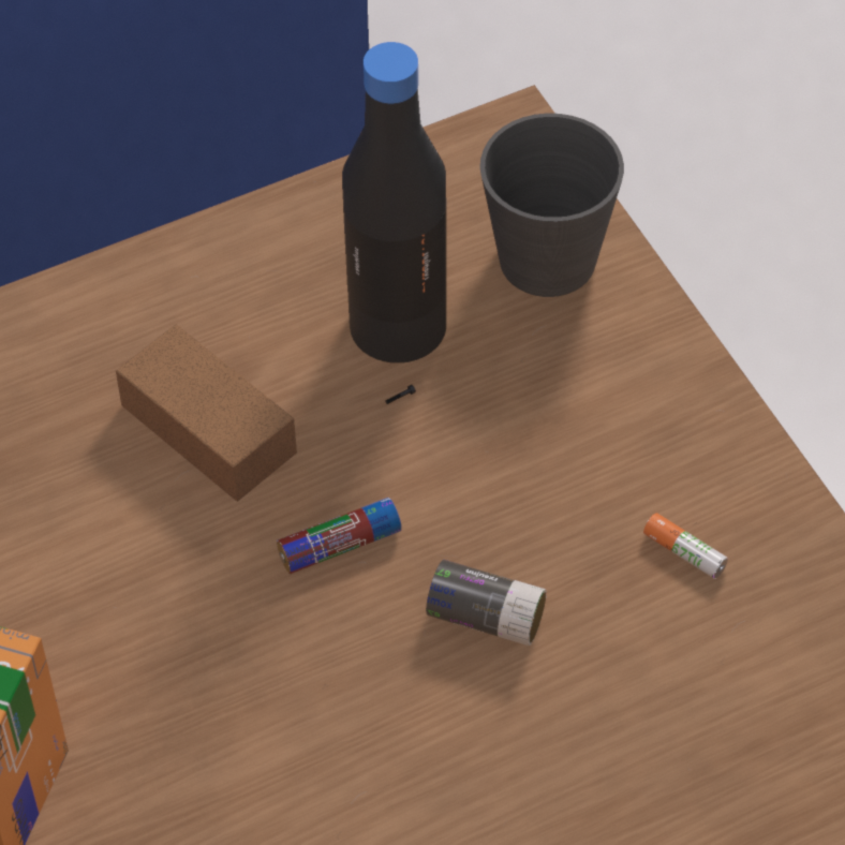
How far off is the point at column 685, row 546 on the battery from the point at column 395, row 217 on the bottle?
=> My estimate is 0.25 m.
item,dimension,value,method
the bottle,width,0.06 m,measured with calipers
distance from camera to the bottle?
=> That's 1.52 m.
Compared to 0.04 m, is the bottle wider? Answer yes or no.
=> Yes.
